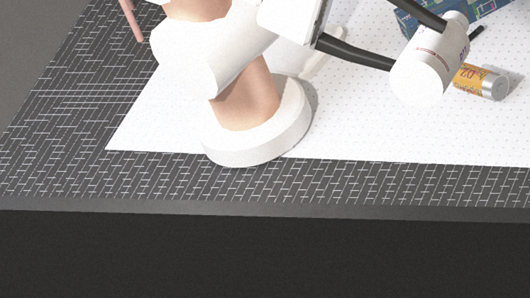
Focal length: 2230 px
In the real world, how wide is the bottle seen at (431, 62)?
approx. 0.06 meters
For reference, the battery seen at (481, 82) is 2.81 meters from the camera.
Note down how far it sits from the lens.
2.81 meters
